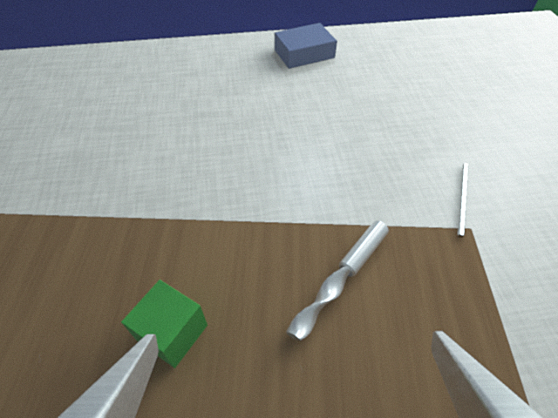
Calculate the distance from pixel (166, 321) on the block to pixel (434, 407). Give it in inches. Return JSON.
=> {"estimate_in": 6.1}
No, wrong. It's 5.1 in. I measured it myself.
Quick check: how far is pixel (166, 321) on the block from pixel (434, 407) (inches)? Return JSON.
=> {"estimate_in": 5.1}
